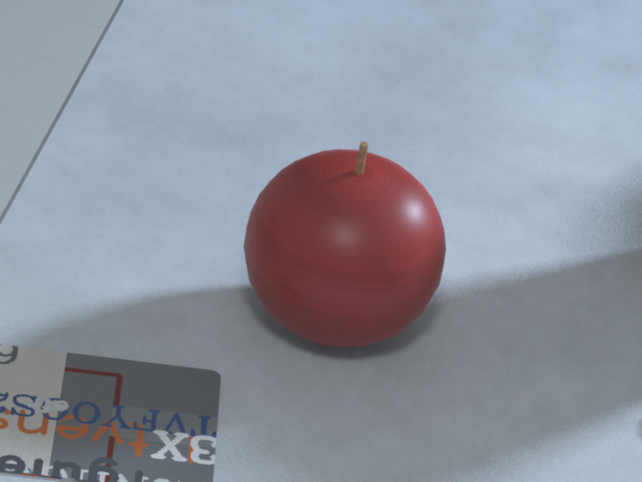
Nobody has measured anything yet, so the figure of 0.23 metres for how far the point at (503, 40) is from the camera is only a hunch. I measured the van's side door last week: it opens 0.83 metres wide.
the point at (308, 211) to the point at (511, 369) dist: 0.085 metres
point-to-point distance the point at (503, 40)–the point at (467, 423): 0.22 metres
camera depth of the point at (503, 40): 0.902 metres
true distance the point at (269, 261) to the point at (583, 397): 0.105 metres
